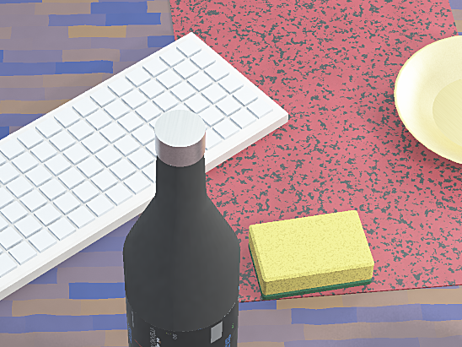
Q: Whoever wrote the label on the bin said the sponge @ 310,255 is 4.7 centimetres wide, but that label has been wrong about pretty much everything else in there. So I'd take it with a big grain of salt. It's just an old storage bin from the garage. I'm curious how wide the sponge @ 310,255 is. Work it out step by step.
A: Distance ~ 119.1 cm
Edges: (305, 217), (316, 292)
Apparent size = sqrt((316 - 305)**2 + (292 - 217)**2) = 76 px
Focal length ~ 1510 px
Physical size = distance * apparent size / focal length = 119.1 * 76 / 1510 = 6.0 cm
